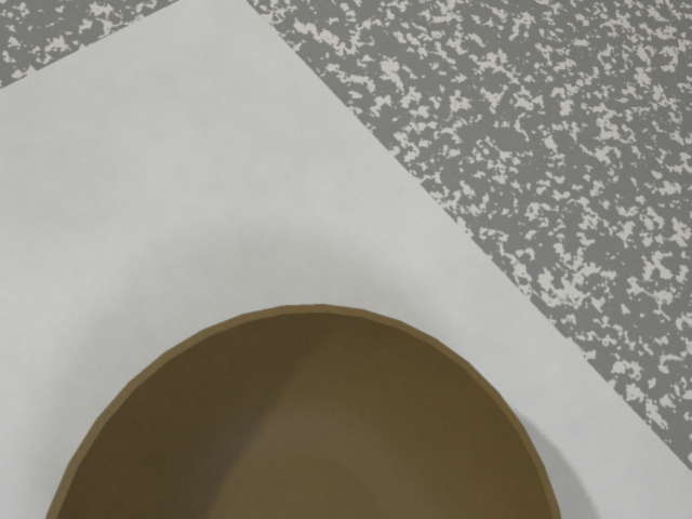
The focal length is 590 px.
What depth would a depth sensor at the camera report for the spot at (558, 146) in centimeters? 31.5
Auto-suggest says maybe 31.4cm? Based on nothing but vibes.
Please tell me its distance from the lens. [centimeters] 31.5
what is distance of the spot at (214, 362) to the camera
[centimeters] 20.6
